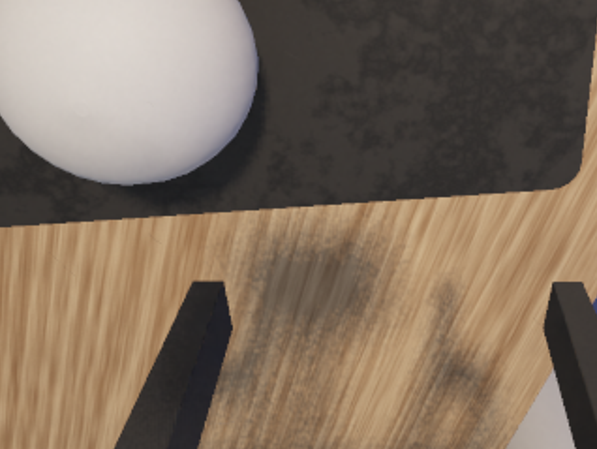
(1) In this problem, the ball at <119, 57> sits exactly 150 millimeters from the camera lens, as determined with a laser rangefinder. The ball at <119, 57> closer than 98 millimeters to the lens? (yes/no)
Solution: no
